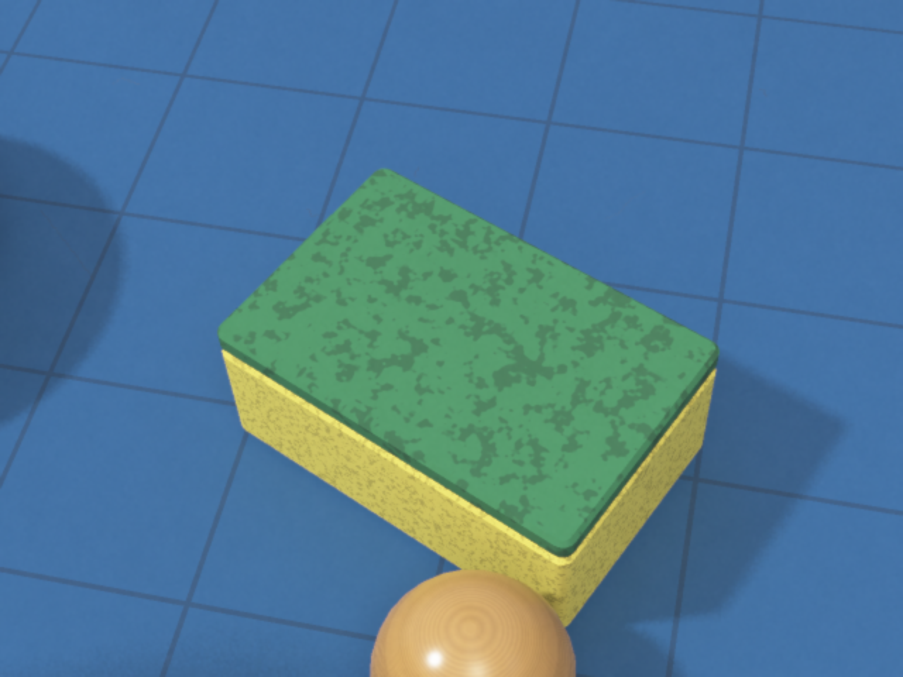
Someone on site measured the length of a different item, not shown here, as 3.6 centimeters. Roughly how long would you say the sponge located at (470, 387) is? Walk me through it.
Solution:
Depth ≈ 32.7 cm
Opposite edges: (269, 276), (662, 497)
Size in pixels = √((662 − 269)² + (497 − 276)²) = 451 px
Focal length ≈ 1510 px
Physical size = depth × size in pixels ÷ focal length = 32.7 × 451 ÷ 1510 = 9.8 cm
